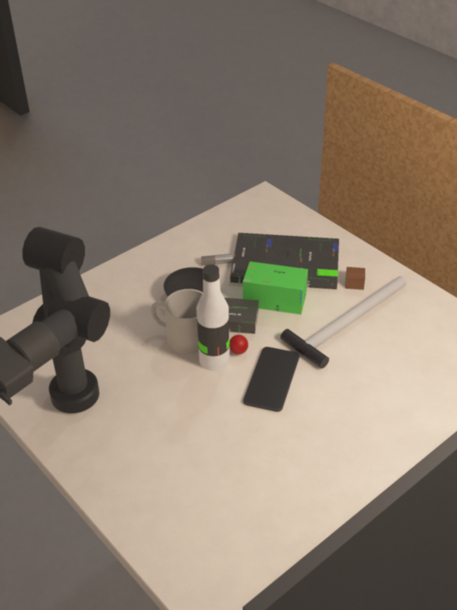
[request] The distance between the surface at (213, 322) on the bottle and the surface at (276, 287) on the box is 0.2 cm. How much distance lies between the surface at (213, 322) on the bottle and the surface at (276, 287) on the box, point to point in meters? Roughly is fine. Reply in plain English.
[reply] I think there's been a mix-up: it looks like 0.2 m, not 0.2 cm.
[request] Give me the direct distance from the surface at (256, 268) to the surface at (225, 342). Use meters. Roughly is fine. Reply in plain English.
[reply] It comes to 0.2 m.
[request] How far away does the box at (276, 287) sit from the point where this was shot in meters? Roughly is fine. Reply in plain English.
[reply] It's 1.7 m away.
